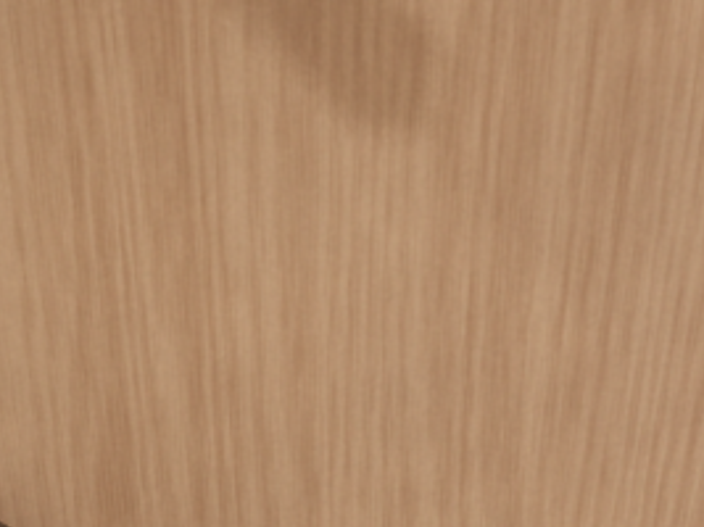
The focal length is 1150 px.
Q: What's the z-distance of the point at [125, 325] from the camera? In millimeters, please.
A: 175
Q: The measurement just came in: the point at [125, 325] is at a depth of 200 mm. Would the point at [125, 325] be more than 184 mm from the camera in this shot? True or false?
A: true
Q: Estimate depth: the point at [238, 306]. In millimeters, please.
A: 197
